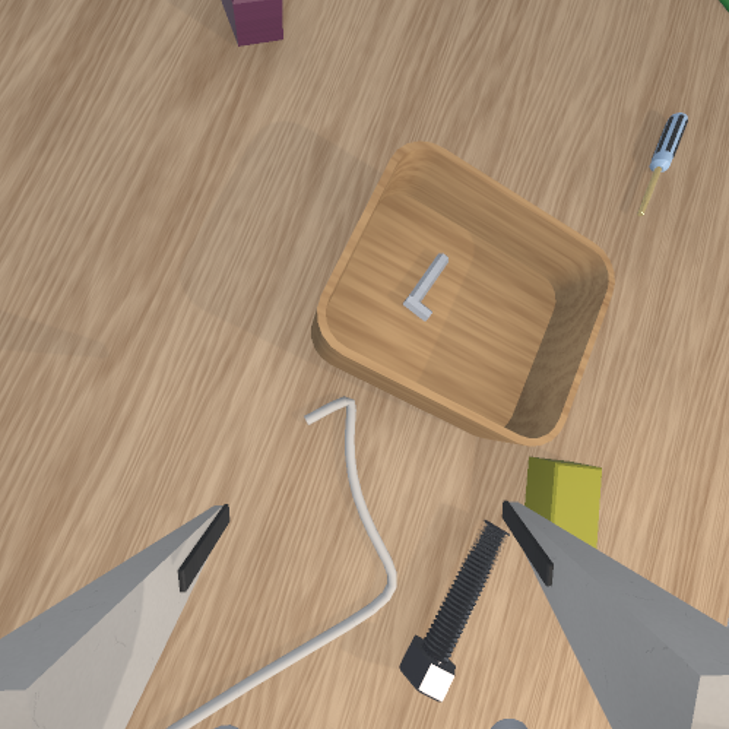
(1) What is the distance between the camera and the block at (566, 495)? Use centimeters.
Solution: ~20.7 cm
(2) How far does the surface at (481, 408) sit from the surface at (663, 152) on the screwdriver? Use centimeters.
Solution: ~22.2 cm
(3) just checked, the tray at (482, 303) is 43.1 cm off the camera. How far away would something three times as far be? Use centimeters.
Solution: 129.3 cm
